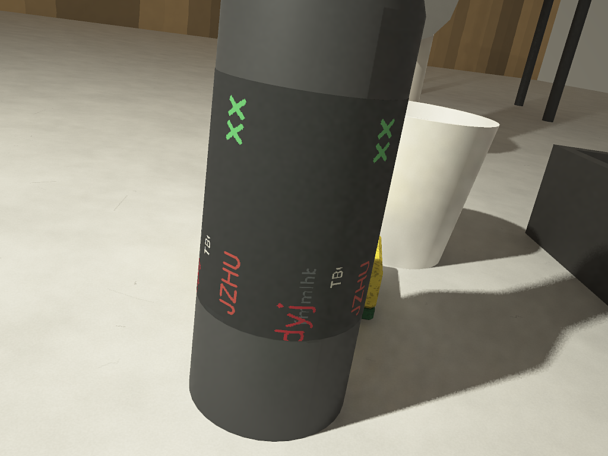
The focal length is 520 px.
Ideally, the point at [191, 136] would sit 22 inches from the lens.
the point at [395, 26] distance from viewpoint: 5 inches.
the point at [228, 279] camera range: 6 inches.
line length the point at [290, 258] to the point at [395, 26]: 3 inches.
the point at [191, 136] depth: 23 inches.
